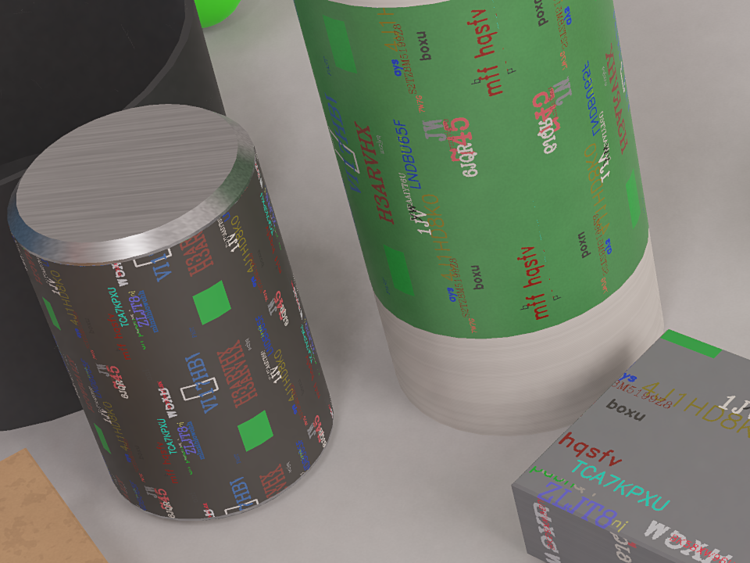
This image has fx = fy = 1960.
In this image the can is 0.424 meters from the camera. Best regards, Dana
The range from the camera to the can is 0.424 meters.
